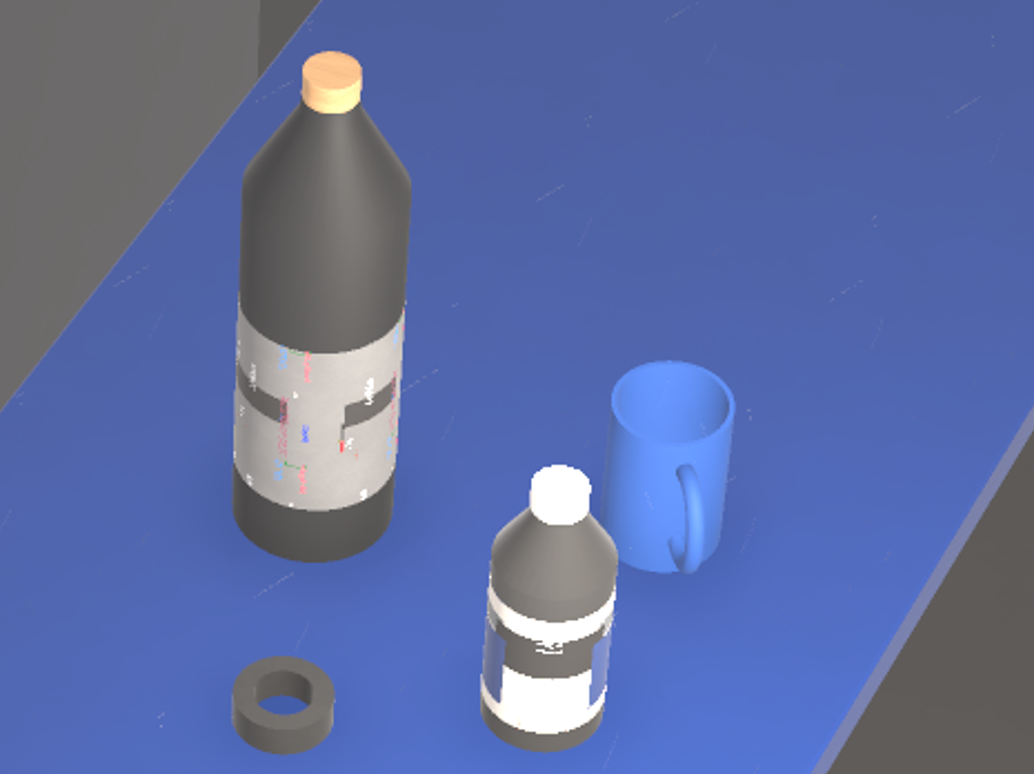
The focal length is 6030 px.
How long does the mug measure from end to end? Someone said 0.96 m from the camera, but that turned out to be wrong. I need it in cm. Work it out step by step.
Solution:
Depth ≈ 324.8 cm
Edge pixels: (656, 571), (677, 361)
Apparent span = √((677 − 656)² + (571 − 361)²) = 211 px
Actual span = depth × apparent span ÷ focal length = 324.8 × 211 ÷ 6030 = 11.4 cm
